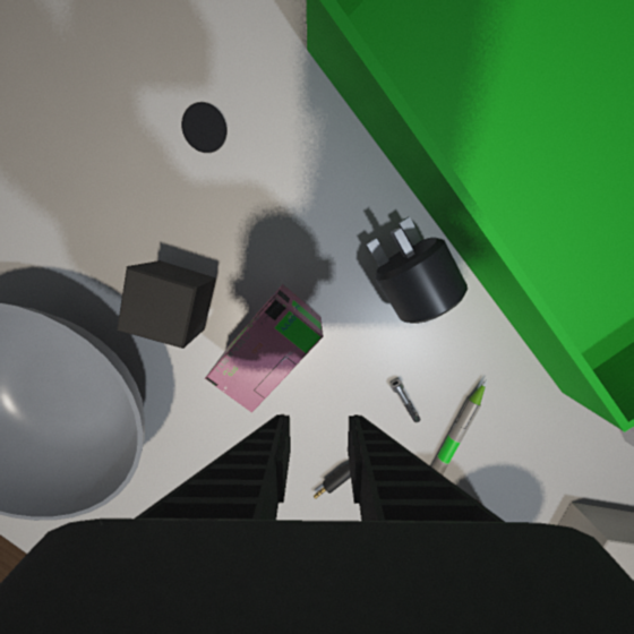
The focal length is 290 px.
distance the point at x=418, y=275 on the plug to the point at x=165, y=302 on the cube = 5.2 inches.
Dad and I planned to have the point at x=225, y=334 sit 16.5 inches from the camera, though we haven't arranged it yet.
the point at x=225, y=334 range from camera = 7.8 inches.
